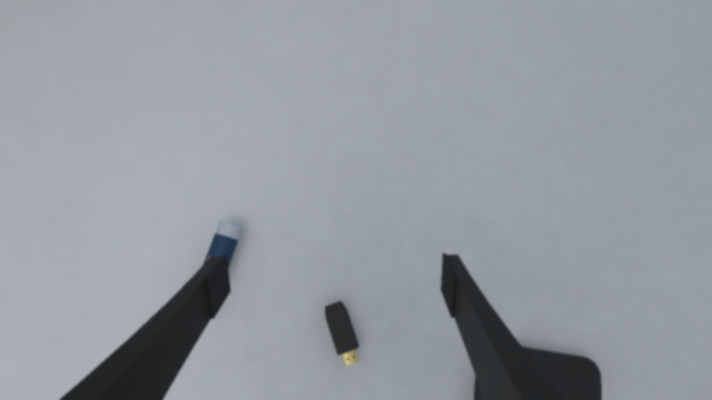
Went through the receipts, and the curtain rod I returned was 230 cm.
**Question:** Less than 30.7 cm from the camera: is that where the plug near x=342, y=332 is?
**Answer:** yes

